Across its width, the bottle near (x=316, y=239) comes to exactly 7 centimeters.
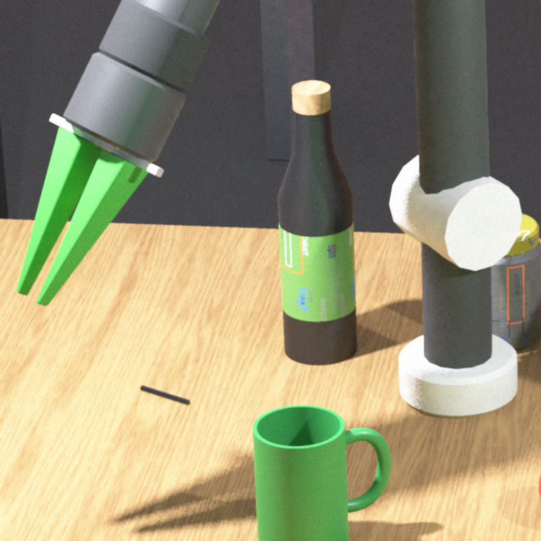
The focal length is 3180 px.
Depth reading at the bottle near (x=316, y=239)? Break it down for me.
Actual span = 7.0 cm (as stated)
Edges: (279, 224), (353, 222)
Span in pixels = √((353 - 279)² + (224 - 222)²) = 74 px
Depth = focal length · actual span / span in pixels = 3180 · 7.0 / 74 = 300.8 cm
